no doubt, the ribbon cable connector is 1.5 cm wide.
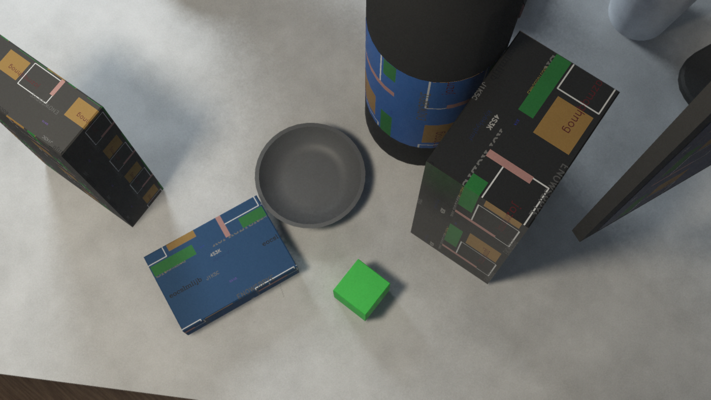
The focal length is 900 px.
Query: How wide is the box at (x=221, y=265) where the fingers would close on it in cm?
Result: The box at (x=221, y=265): about 6.3 cm.
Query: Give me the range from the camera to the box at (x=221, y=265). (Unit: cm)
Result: I'd say 62.8 cm.
